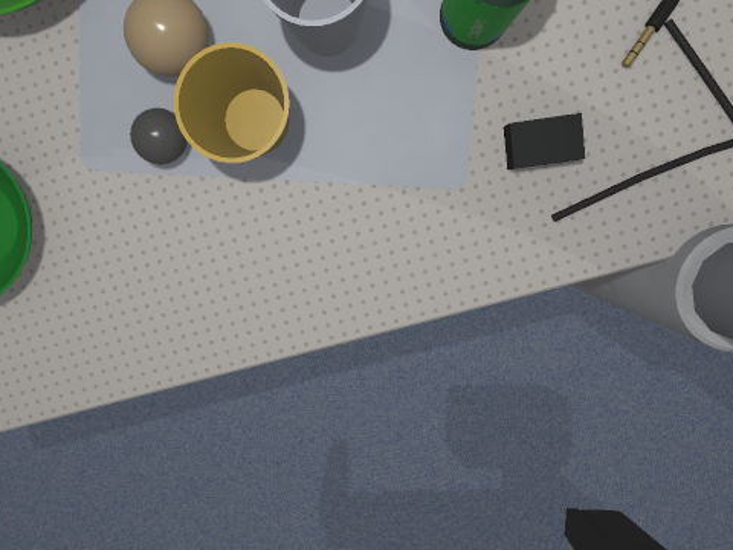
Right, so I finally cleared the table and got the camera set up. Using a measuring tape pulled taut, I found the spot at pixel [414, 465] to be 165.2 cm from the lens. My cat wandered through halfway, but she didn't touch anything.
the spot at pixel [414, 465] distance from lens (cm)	165.2
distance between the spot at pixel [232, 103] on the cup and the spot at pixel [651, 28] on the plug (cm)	34
